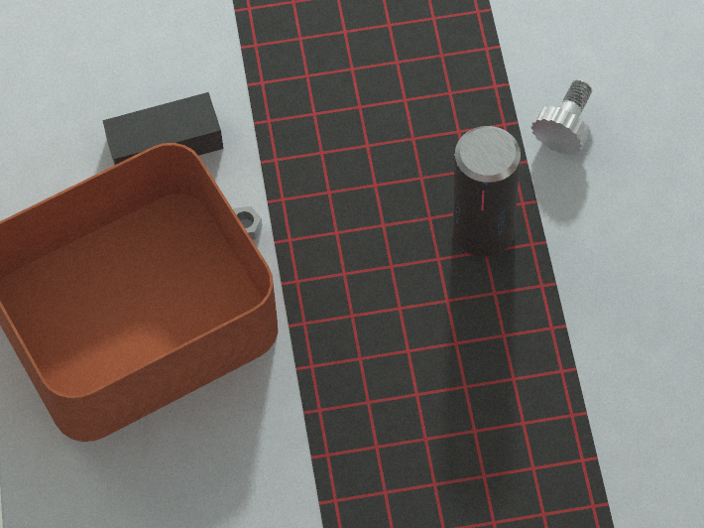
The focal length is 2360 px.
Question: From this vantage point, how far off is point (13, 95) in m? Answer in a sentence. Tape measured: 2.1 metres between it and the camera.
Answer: Along the camera's viewing axis, point (13, 95) is 2.1 metres out.

